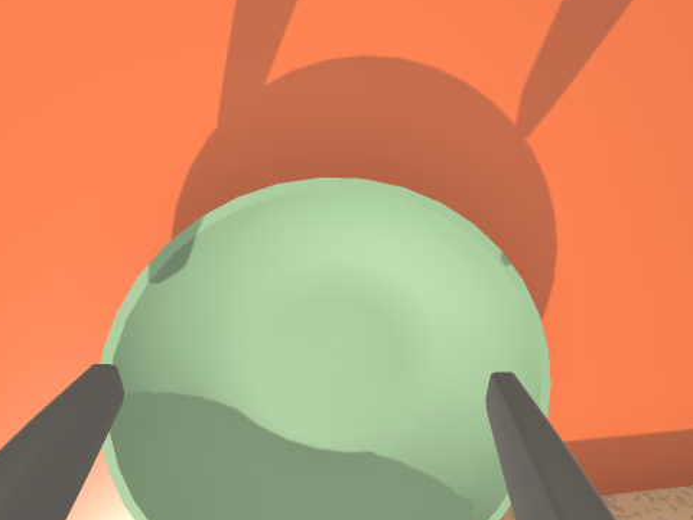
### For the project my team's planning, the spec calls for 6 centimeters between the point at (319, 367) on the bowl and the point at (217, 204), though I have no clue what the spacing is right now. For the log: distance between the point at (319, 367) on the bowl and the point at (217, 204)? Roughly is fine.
7 centimeters.

